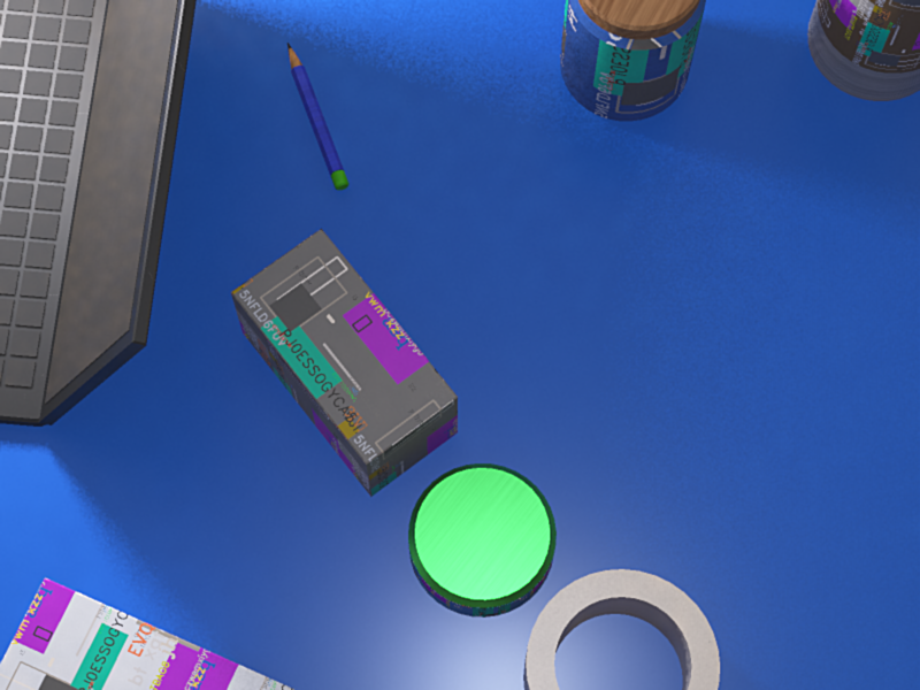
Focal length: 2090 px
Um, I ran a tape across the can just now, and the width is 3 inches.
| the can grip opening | 3 inches |
